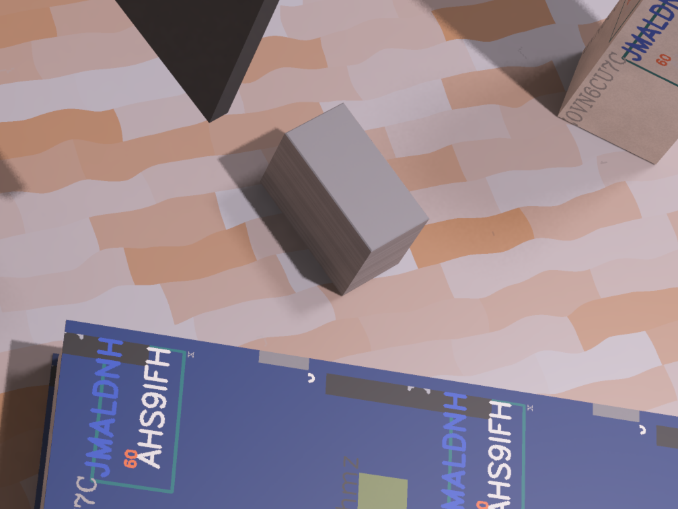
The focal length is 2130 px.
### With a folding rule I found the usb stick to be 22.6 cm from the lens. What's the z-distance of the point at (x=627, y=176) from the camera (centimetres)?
approximately 88.6 centimetres

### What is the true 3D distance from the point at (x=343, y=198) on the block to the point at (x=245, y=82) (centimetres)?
approximately 8.6 centimetres

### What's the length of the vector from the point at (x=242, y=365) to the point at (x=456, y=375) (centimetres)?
approximately 9.9 centimetres

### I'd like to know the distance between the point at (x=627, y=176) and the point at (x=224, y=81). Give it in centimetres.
approximately 25.1 centimetres

